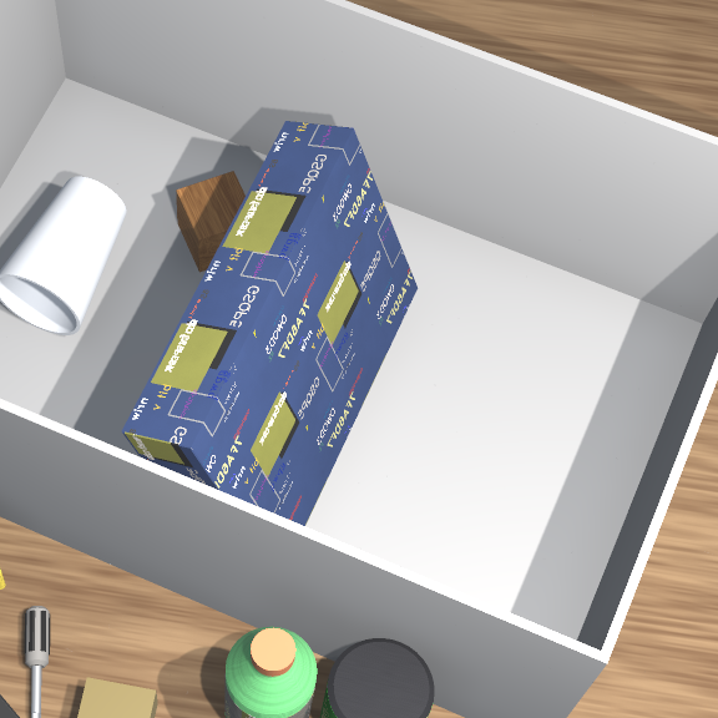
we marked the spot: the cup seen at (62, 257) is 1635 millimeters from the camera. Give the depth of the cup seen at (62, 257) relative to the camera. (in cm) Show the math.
Distance = 163.5 cm (as stated)
There's nothing to calculate: the depth is 163.5 cm.
